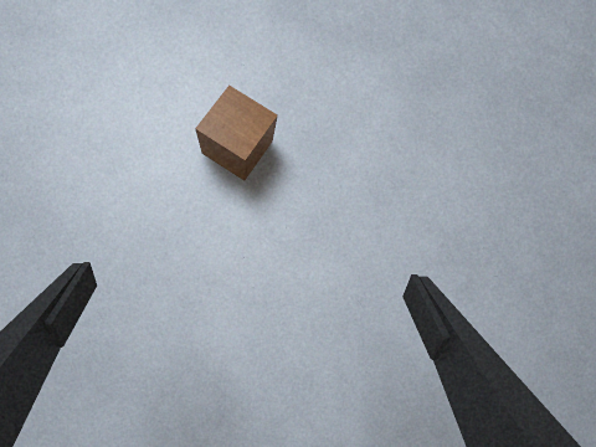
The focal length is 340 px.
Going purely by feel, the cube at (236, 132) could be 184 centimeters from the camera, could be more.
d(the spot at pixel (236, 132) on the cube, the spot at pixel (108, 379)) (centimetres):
16
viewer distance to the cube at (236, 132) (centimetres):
19
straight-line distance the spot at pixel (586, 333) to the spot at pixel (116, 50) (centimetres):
36
